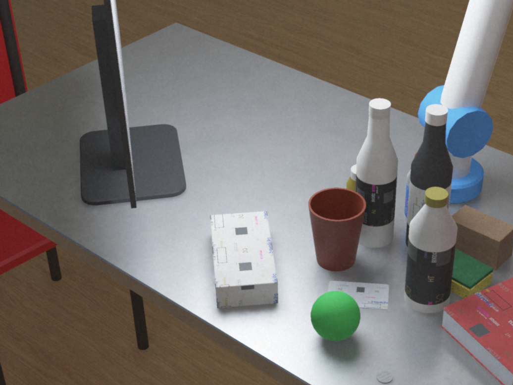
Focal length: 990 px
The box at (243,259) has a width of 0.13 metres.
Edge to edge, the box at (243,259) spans 0.13 metres.
